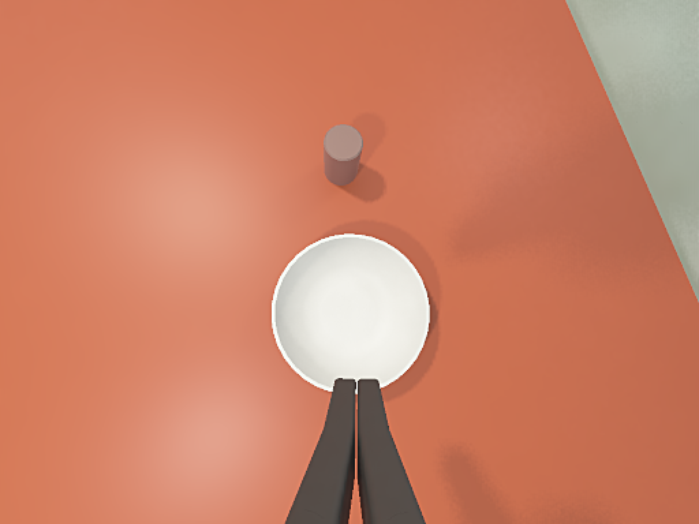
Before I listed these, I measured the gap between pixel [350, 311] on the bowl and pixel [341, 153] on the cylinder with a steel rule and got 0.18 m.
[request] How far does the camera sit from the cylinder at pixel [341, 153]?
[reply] Around 0.382 m
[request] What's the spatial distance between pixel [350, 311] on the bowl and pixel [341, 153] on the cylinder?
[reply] 0.18 m
